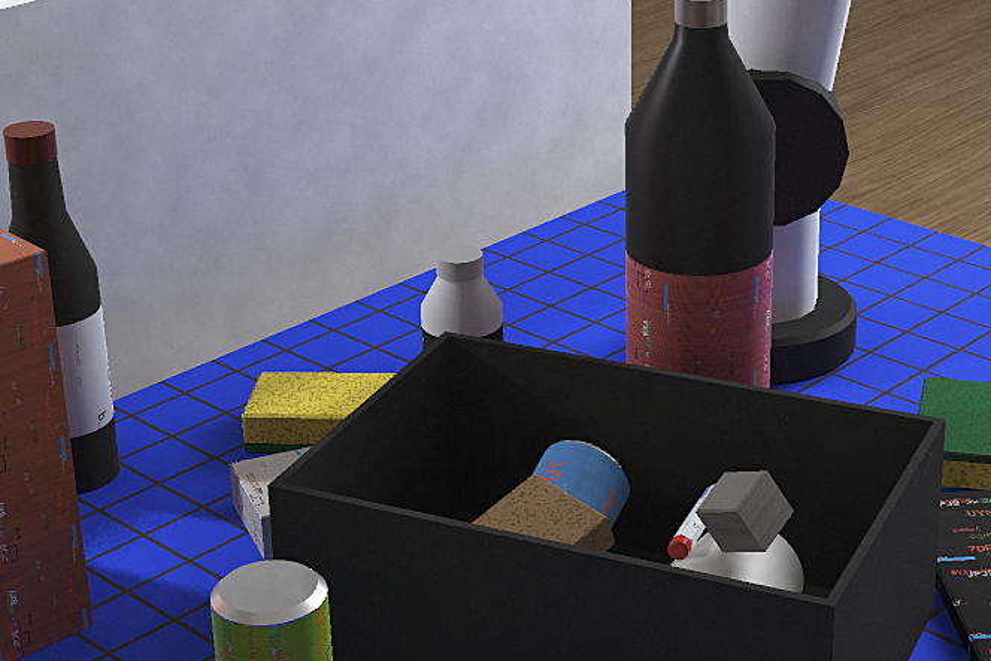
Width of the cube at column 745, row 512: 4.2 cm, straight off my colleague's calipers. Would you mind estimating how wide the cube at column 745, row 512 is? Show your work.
Physical span = 4.2 cm (from the question)
So the width is 4.2 cm.
